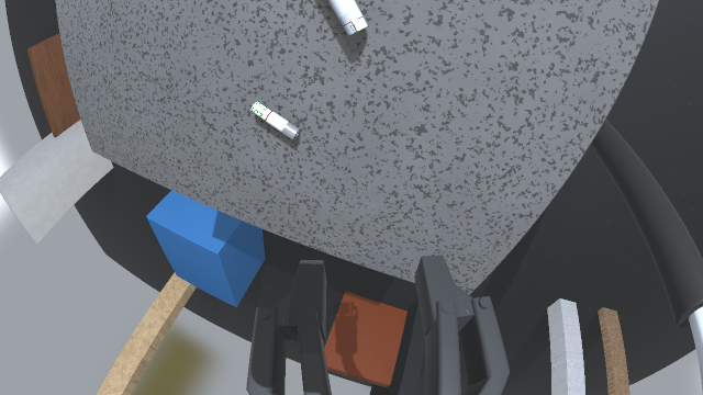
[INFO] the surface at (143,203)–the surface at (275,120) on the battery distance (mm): 2649
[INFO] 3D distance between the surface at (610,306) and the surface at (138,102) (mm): 2446
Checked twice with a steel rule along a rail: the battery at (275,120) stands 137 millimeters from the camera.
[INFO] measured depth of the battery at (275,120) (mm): 137
